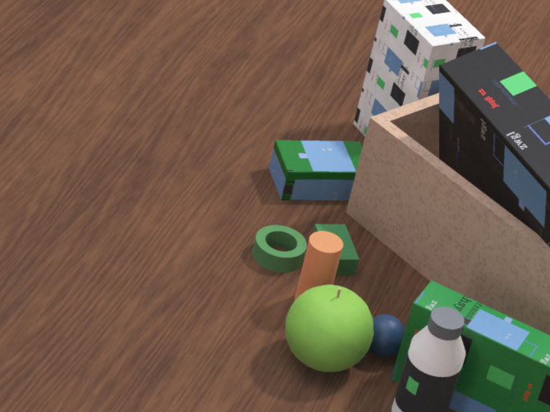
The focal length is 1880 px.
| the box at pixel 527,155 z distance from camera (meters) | 1.7 |
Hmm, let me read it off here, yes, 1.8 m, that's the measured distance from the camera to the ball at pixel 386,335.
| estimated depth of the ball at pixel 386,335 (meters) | 1.8 |
